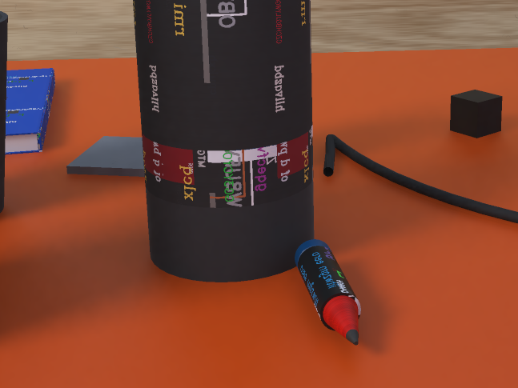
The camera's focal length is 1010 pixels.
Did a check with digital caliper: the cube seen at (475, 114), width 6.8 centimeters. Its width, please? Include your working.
Real span = 6.8 cm (your figure)
No estimate is needed, so the answer is 6.8 cm.
